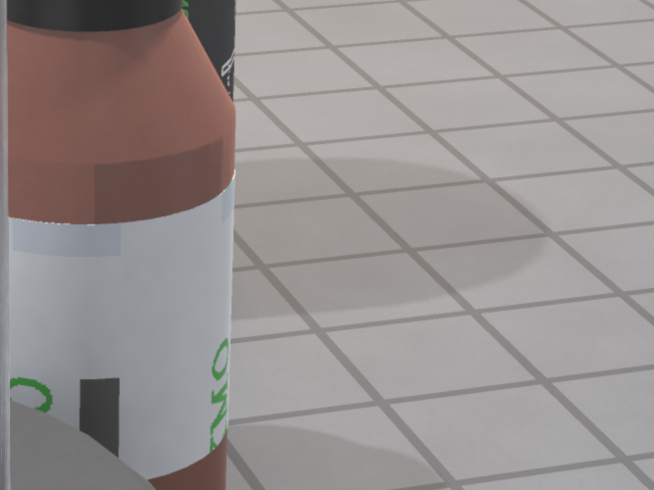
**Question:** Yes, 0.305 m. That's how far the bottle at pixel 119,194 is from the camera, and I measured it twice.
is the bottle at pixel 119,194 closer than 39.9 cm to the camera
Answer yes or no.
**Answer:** Yes

